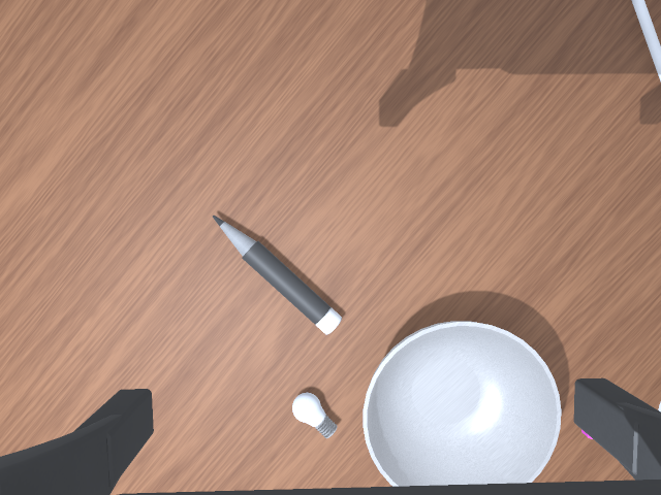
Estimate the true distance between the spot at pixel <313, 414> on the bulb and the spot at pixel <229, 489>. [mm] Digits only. 107
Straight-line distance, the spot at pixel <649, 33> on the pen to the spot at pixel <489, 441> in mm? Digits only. 339
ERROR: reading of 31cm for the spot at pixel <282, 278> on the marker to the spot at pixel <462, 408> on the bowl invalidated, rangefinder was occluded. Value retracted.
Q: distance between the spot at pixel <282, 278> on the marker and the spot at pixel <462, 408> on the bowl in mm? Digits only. 183
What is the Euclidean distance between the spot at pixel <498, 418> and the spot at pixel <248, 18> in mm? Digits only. 373
